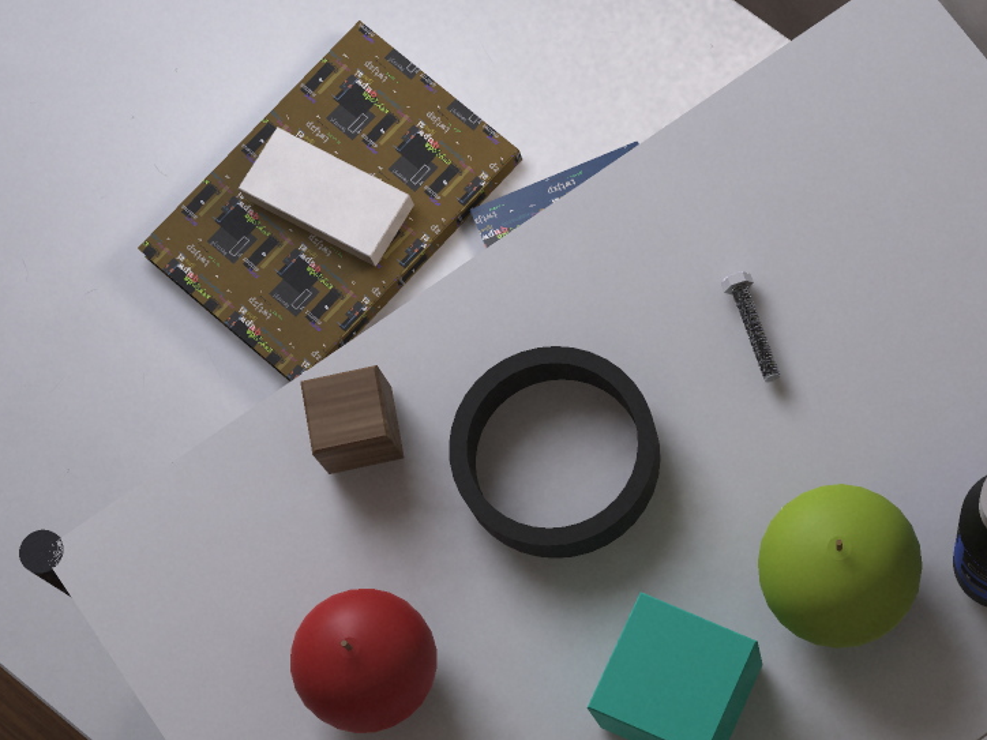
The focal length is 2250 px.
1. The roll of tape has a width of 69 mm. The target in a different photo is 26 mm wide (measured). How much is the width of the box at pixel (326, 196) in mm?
about 44 mm
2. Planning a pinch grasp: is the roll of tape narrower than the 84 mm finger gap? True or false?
true
